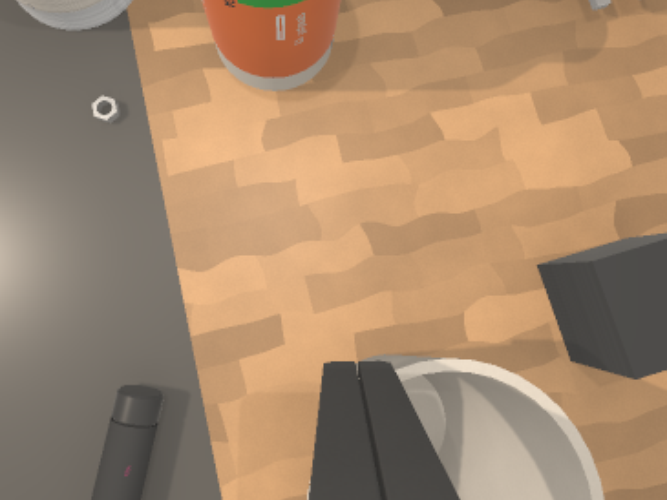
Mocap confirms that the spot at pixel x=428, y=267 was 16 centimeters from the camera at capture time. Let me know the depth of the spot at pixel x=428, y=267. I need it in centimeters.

16

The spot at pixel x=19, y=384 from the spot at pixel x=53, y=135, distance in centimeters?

7.3

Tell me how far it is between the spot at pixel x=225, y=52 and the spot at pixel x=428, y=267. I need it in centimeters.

8.7

